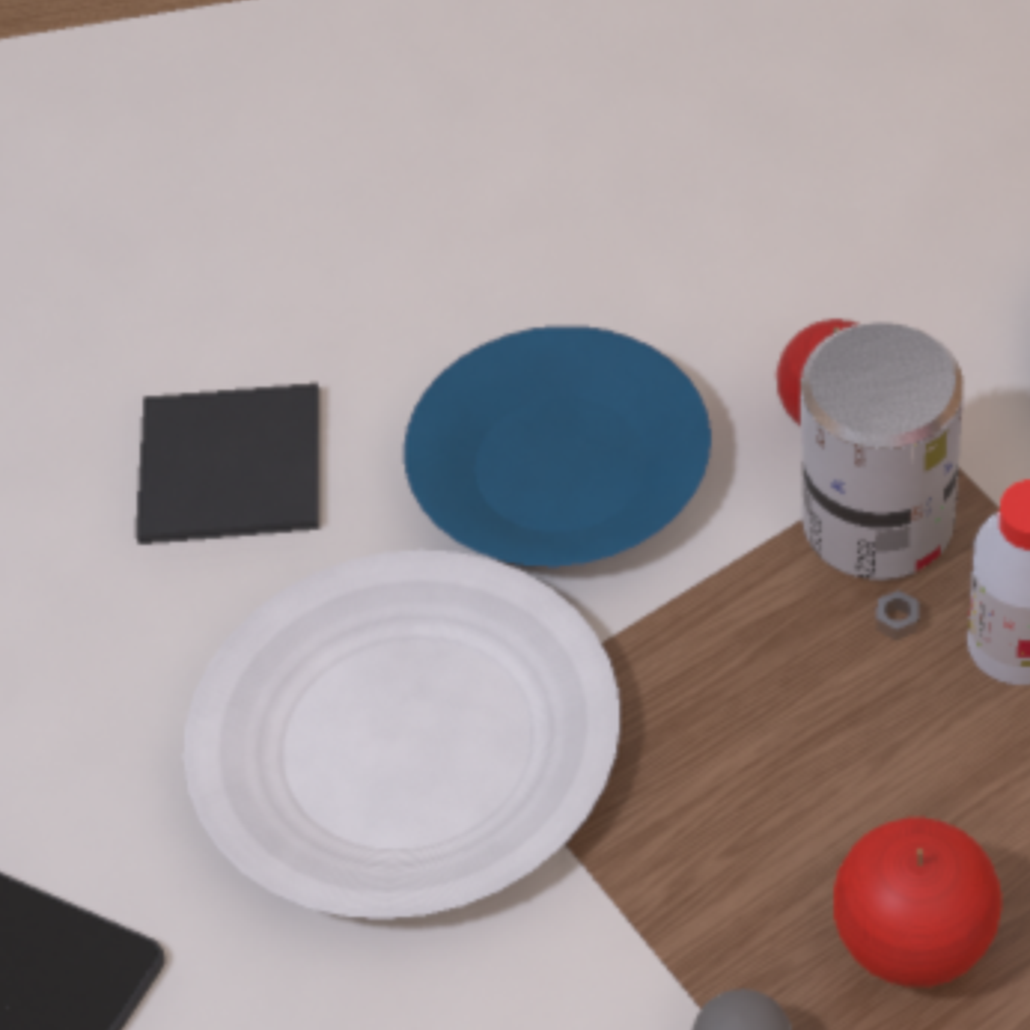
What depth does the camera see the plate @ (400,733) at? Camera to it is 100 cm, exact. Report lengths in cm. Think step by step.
Distance = 100.0 cm (given)
There's nothing to calculate: the depth is 100.0 cm.
